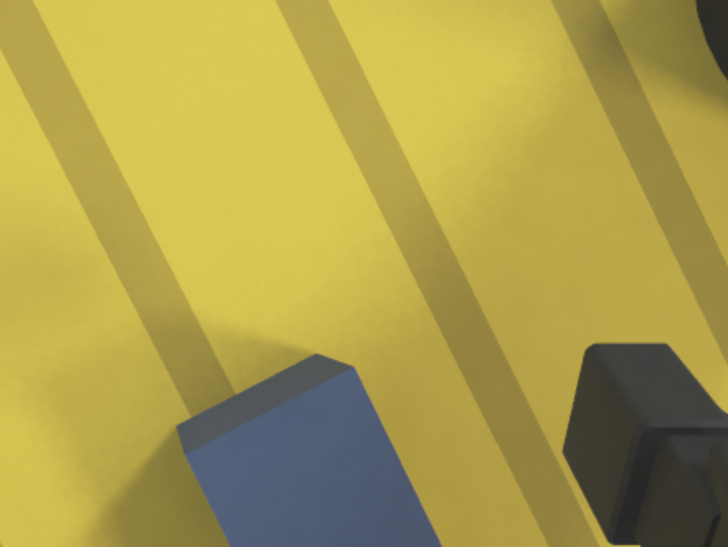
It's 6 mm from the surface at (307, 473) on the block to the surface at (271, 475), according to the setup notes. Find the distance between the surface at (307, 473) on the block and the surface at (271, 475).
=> The vector from the surface at (307, 473) on the block to the surface at (271, 475) has a length of 6 mm.
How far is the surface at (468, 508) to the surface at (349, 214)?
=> Between the surface at (468, 508) and the surface at (349, 214), the distance is 64 mm.
